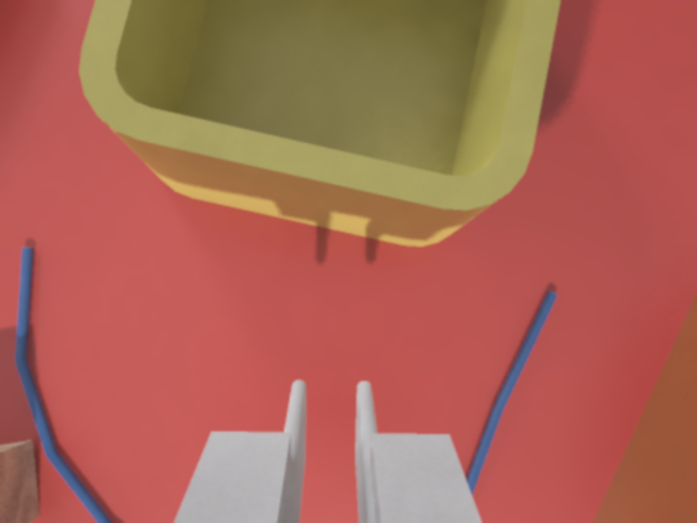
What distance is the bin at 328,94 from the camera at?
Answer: Somewhere near 8 in.
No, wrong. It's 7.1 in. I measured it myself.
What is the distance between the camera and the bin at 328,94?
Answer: 7.1 in from the camera.
